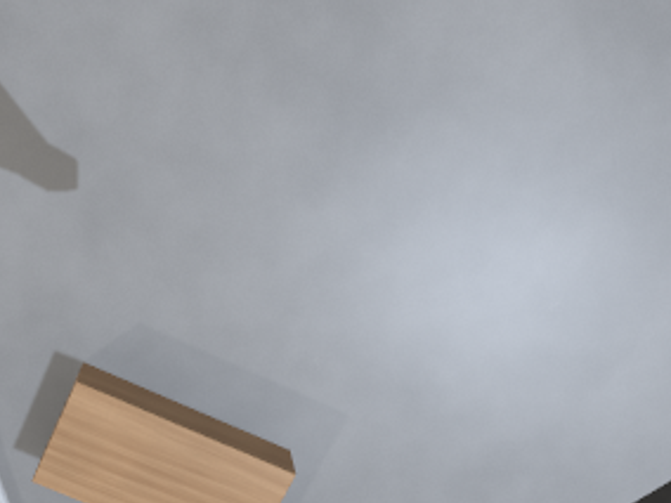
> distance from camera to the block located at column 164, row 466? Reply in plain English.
It's roughly 0.305 m from the lens.
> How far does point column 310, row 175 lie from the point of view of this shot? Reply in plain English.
Maybe 0.315 m.
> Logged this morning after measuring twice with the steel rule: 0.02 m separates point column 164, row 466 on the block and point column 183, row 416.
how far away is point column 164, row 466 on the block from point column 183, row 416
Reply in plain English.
Straight line: 0.02 m.
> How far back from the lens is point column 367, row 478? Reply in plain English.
Depth: 0.348 m.
